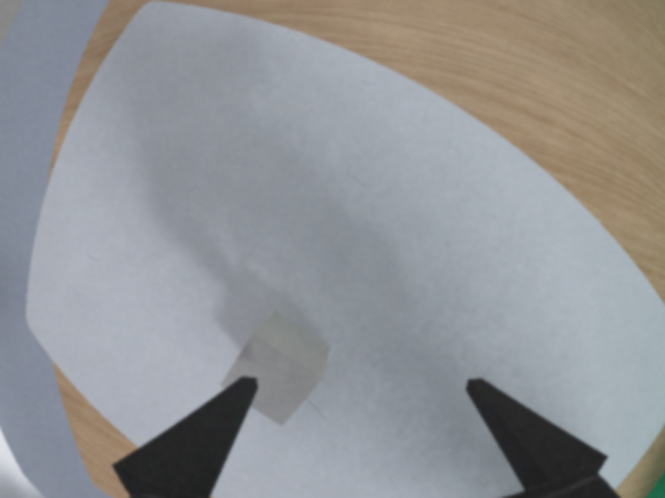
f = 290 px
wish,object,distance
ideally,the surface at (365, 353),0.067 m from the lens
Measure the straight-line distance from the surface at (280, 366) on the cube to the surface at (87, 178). approx. 0.176 m
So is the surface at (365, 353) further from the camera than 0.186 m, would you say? no
